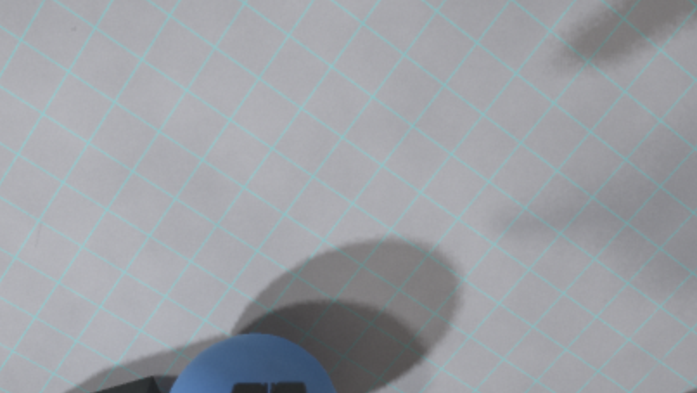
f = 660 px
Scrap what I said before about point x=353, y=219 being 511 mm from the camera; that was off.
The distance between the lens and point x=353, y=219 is 256 mm.
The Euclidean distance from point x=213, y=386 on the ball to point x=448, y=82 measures 136 mm.
